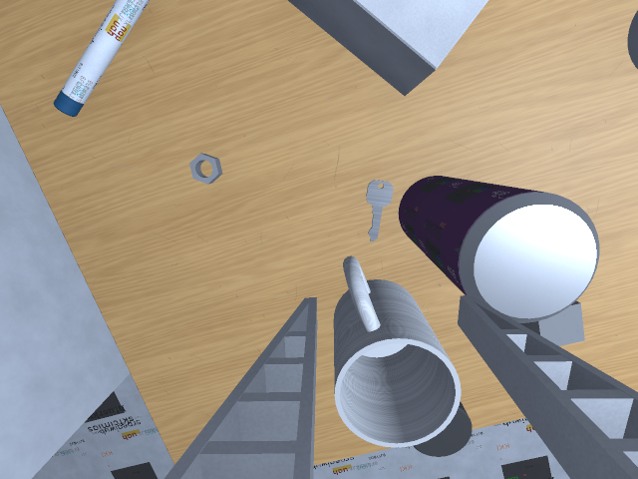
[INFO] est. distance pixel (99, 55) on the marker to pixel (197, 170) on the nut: 9.6 cm
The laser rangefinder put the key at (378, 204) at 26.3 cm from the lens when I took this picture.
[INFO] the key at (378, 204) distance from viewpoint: 26.3 cm
